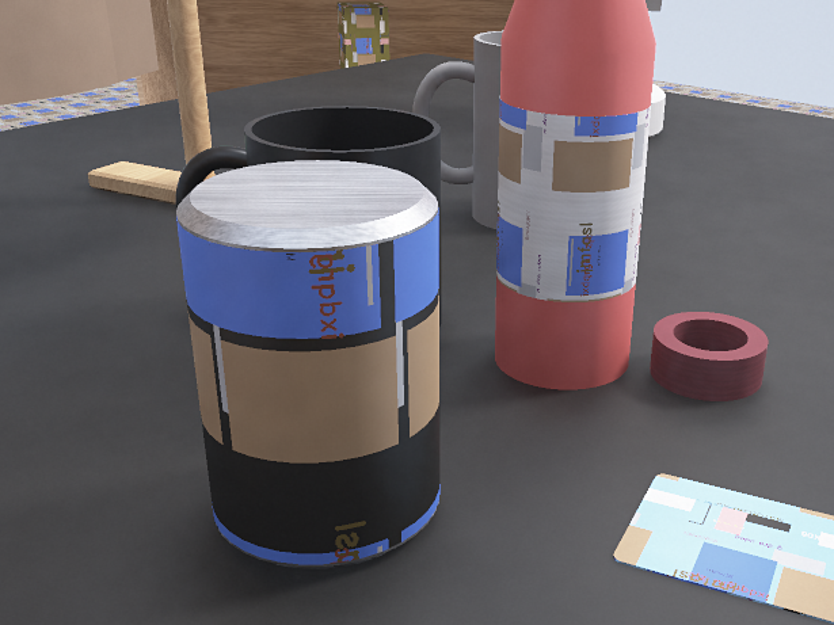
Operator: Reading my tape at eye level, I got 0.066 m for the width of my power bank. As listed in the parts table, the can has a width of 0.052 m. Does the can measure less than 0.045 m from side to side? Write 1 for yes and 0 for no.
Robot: 0
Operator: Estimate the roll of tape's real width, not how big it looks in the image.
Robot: 0.035 m
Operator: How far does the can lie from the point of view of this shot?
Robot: 0.197 m
